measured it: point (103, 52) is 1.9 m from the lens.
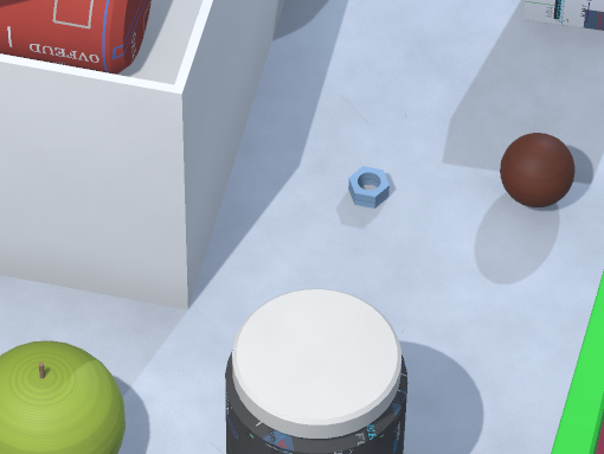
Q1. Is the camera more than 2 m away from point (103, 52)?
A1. no

